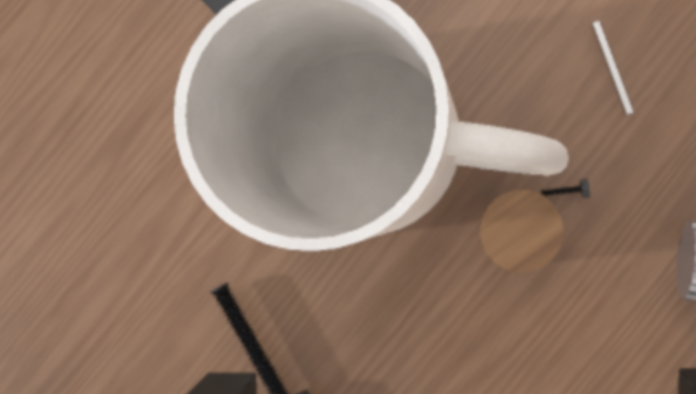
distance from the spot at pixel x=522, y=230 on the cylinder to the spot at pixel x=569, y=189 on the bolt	35 mm.
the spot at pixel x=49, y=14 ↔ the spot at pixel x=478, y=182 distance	181 mm.
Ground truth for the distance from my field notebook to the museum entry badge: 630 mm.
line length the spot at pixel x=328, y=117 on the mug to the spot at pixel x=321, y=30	51 mm.
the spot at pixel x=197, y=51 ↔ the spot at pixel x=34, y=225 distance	150 mm.
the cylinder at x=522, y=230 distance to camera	286 mm.
